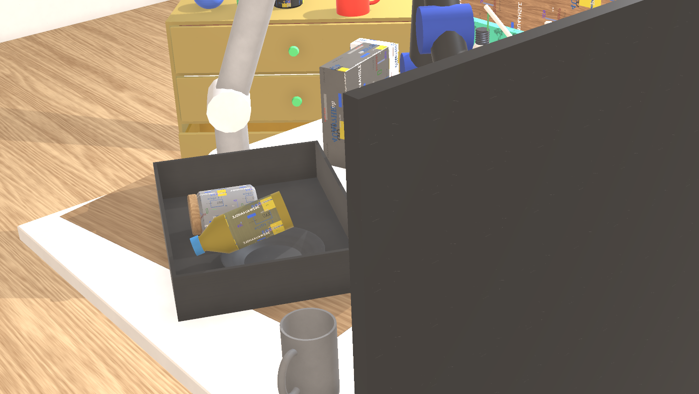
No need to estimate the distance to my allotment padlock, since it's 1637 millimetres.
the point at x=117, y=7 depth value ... 5085 millimetres
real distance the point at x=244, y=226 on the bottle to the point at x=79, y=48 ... 3379 millimetres
